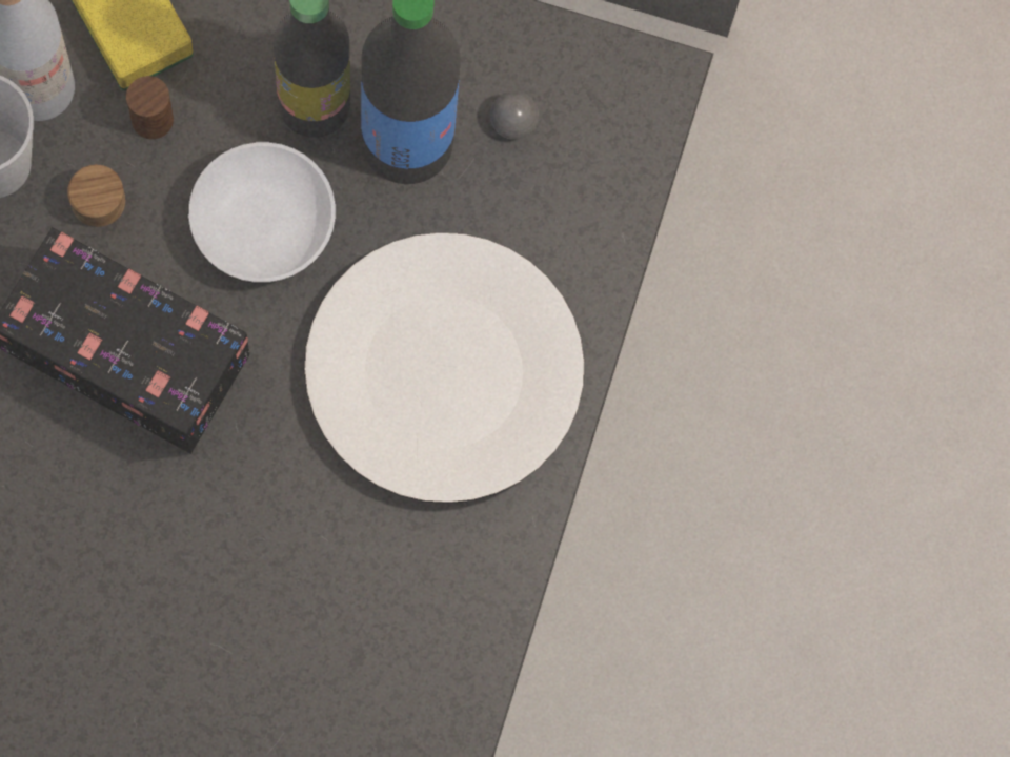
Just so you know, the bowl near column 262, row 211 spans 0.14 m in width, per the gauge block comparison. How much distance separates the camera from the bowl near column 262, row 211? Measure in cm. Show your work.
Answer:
Actual span = 14.0 cm (from the question)
Edge pixels: (189, 212), (335, 212)
Span in the image = 335 − 189 = 146 px
Focal length ≈ 2900 px
Distance = focal length × actual span ÷ span in the image = 2900 × 14.0 ÷ 146 = 278.1 cm
